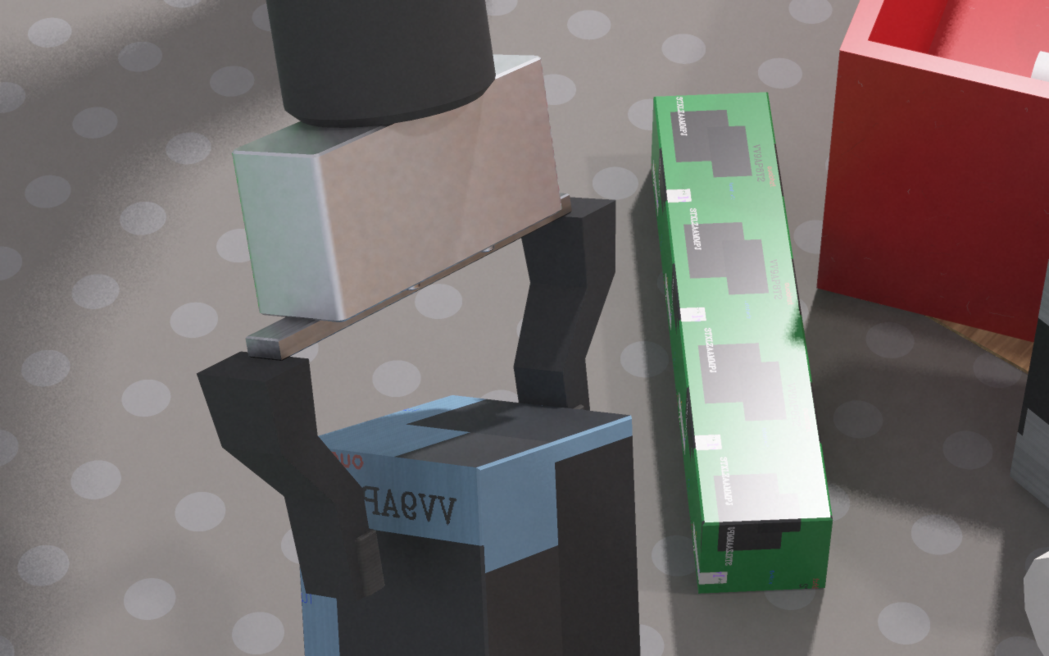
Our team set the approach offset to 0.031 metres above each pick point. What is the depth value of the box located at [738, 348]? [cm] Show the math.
Real size ~ 4.9 cm
Endpoints: (671, 349), (804, 335)
Size in the image = sqrt((804 - 671)**2 + (349 - 335)**2) = 134 px
Focal length ~ 2990 px
Depth = focal length * real size / size in the image = 2990 * 4.9 / 134 = 109.3 cm
